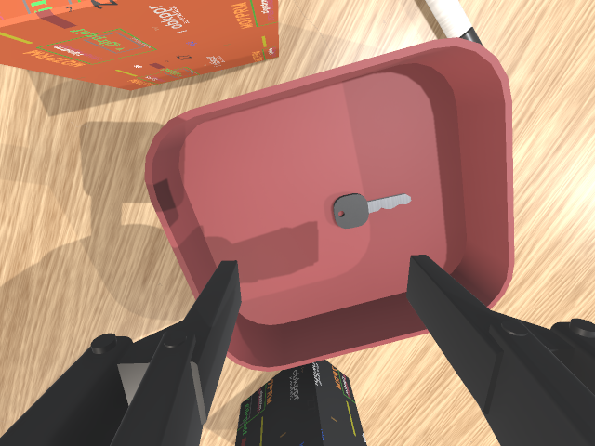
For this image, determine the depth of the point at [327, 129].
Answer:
16.4 centimetres.
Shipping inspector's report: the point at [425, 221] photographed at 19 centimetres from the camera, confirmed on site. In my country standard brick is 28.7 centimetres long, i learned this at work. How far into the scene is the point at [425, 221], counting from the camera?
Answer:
19 centimetres.
